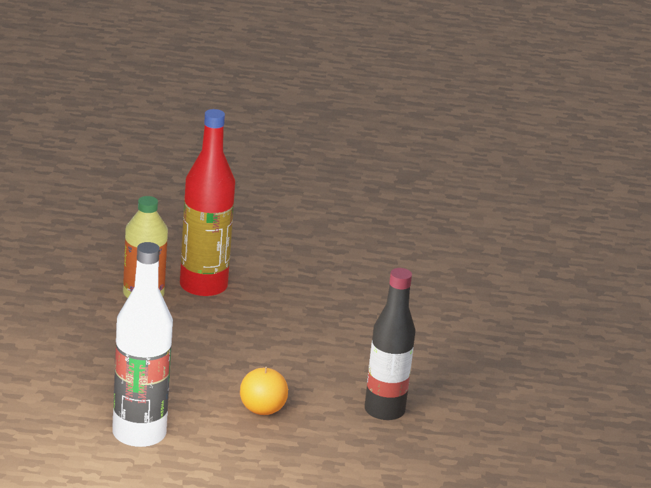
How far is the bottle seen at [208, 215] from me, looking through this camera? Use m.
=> 3.18 m
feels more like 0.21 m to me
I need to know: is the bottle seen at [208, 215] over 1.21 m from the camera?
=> Yes
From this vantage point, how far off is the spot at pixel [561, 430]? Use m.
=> 3.02 m
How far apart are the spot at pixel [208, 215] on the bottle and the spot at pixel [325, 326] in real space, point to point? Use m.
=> 0.25 m
